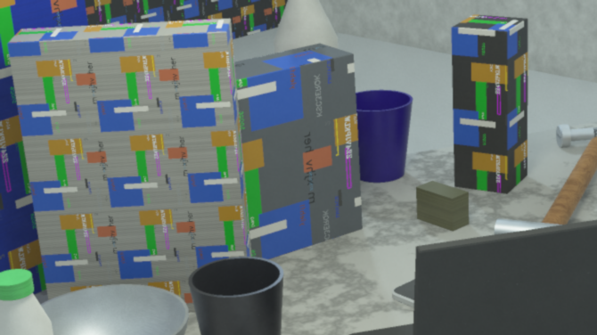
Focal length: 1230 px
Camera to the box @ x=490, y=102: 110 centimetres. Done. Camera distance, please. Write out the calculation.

Depth ≈ 110.0 cm (from the question)
So the depth is 110.0 cm.
